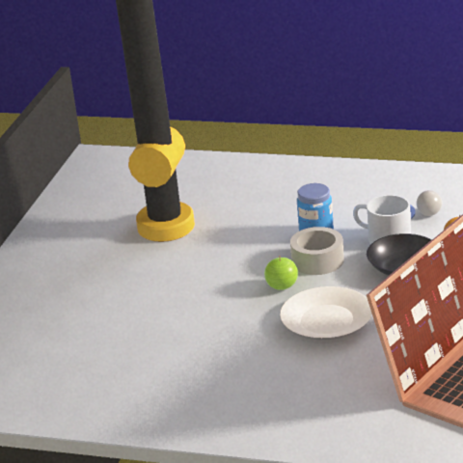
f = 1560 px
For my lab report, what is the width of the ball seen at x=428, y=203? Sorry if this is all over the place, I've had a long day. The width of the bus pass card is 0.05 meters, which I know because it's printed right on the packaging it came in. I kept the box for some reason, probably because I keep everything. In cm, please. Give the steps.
Depth ≈ 318.0 cm
Opposite edges: (416, 203), (441, 203)
Apparent span = 441 − 416 = 25 px
Actual span = depth × apparent span / focal length = 318.0 × 25 / 1560 = 5.1 cm
